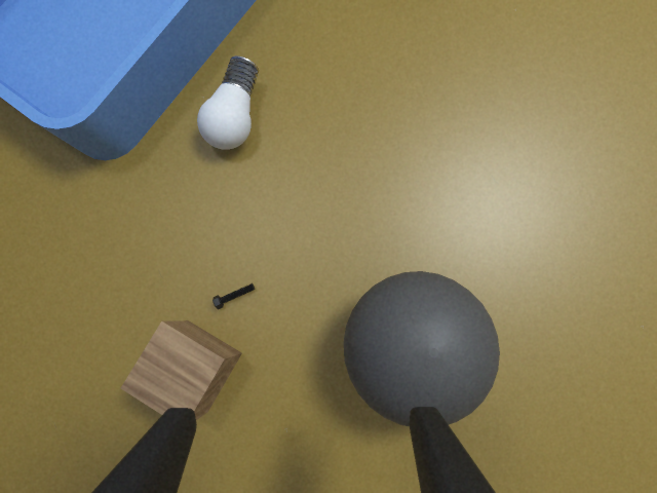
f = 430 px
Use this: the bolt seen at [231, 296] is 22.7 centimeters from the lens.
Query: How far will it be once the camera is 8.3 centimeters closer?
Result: 14.4 centimeters
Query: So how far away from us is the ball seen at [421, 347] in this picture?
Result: ~15.9 centimeters
